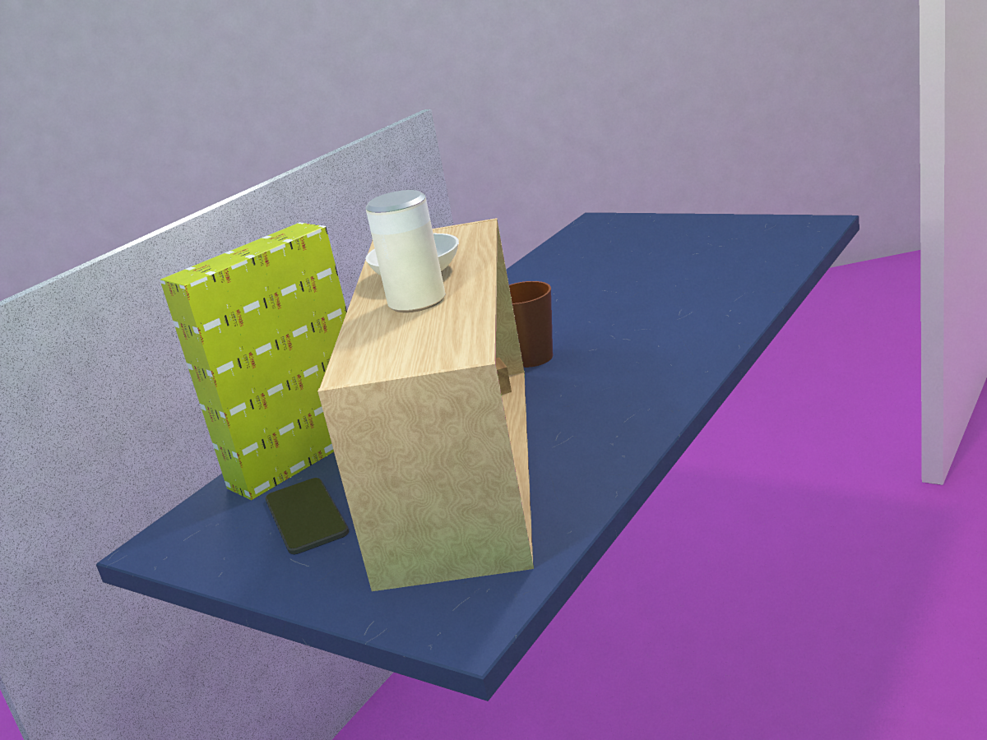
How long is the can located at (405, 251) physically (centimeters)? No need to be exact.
About 13 cm
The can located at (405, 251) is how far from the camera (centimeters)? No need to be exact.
About 114 cm
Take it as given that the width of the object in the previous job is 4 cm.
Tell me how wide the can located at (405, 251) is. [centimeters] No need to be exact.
About 6 cm
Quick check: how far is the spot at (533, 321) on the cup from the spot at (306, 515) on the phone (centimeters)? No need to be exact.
About 45 cm
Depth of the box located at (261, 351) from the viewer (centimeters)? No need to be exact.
About 131 cm
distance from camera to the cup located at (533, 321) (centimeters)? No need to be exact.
About 152 cm
